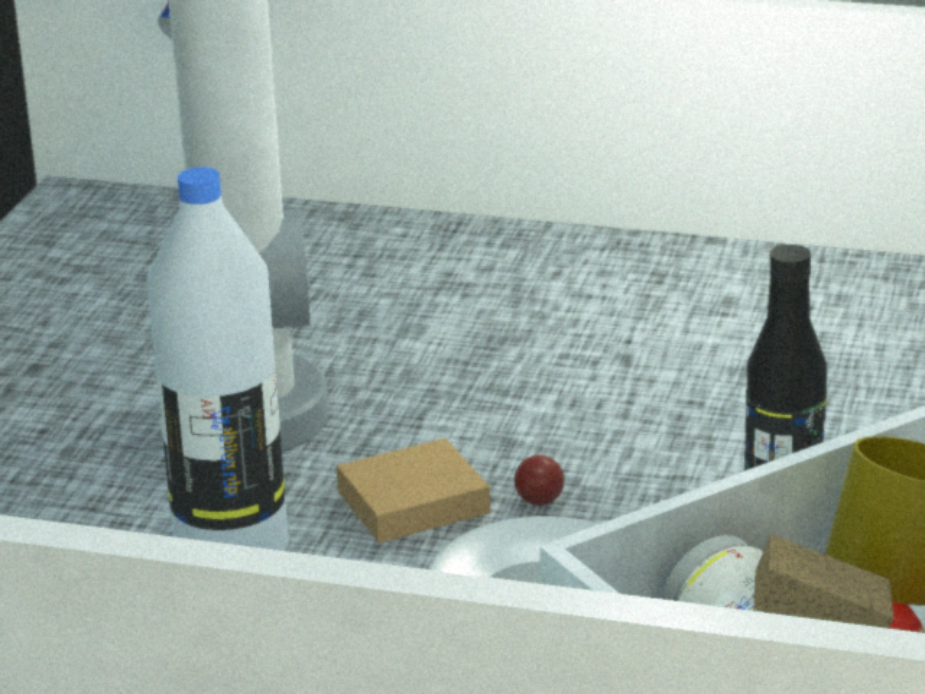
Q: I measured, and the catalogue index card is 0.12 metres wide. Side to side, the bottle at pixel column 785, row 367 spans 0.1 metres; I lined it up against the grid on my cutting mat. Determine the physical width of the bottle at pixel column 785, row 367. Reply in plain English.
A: The true width of the bottle at pixel column 785, row 367 is 0.1 metres.
